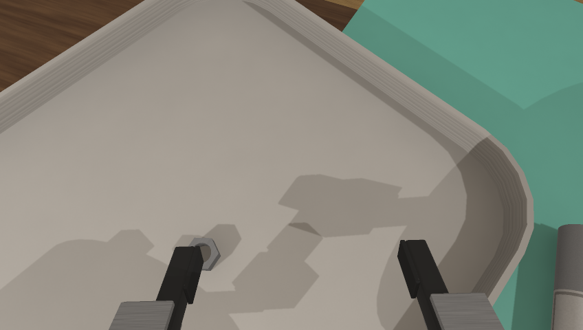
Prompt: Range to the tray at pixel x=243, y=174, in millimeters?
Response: 211

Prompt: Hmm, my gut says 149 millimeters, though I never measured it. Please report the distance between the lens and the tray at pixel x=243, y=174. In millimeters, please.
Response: 211

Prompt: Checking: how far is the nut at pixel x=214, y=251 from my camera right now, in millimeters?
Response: 183

